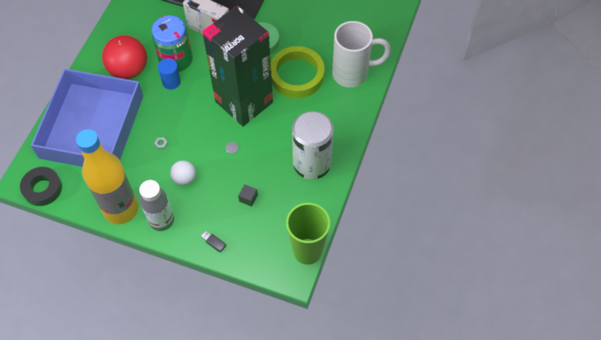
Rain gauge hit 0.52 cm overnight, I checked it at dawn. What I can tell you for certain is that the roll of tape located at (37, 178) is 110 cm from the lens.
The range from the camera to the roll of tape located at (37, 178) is 110 cm.
